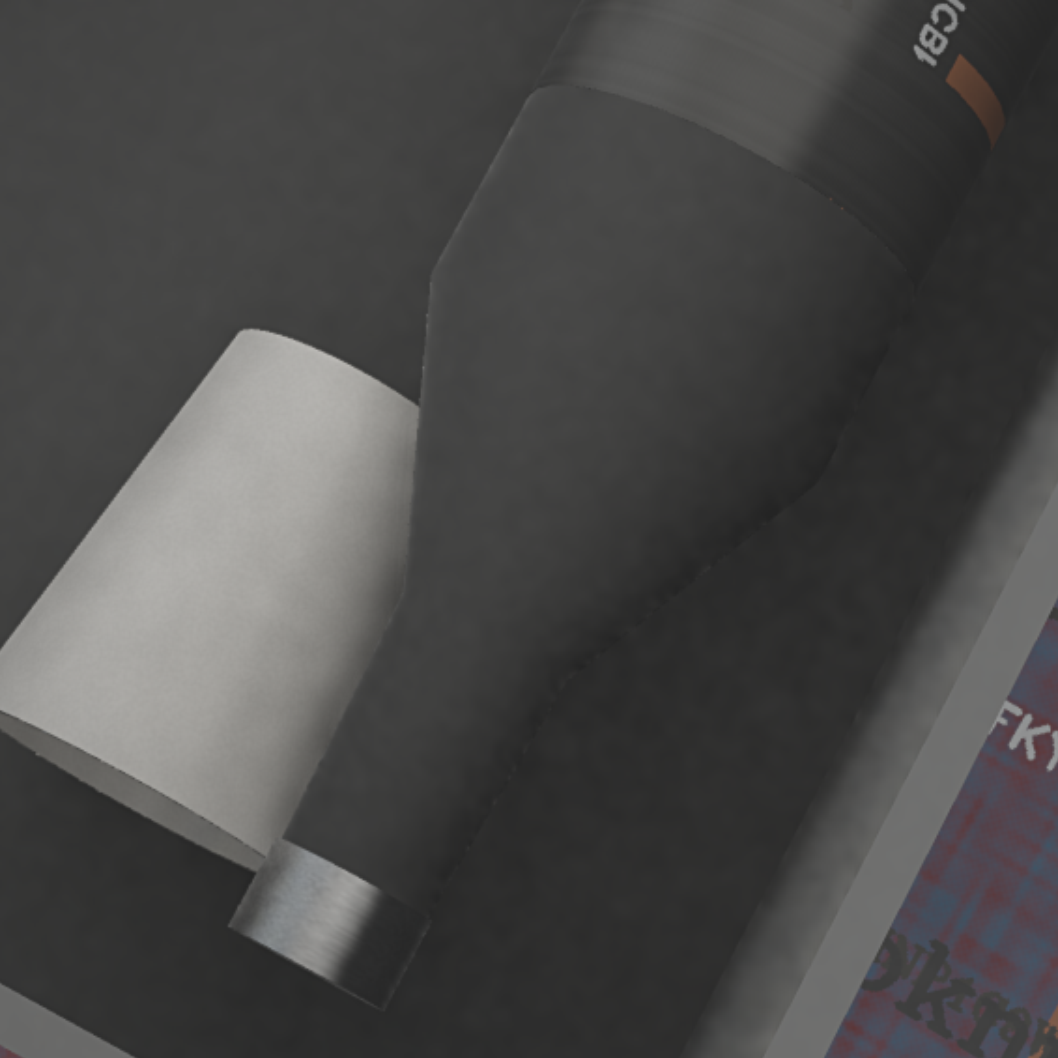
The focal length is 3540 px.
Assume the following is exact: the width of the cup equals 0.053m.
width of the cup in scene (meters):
0.053
